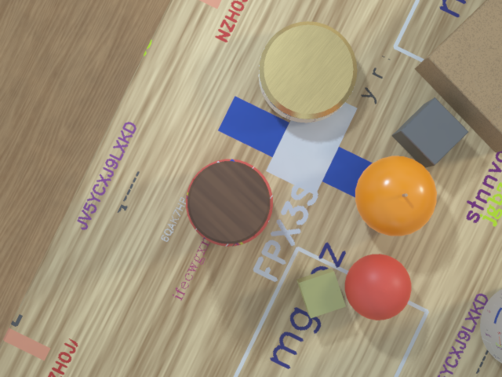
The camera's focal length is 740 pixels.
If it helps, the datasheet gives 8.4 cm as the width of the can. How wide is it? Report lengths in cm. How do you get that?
Physical size = 8.4 cm (as stated)
There's nothing to calculate: the width is 8.4 cm.
